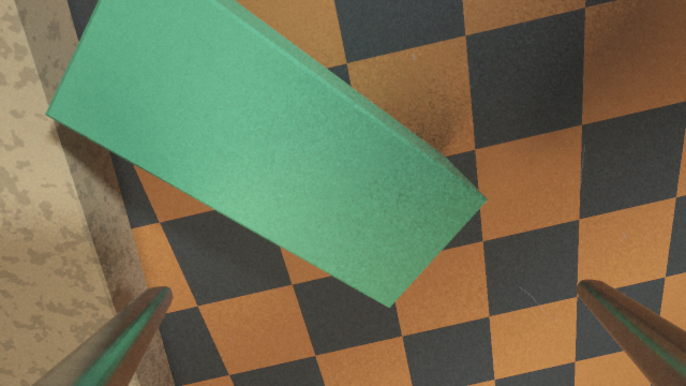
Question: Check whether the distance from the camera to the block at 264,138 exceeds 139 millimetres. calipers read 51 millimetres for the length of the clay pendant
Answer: No.

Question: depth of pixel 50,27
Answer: 101 millimetres.

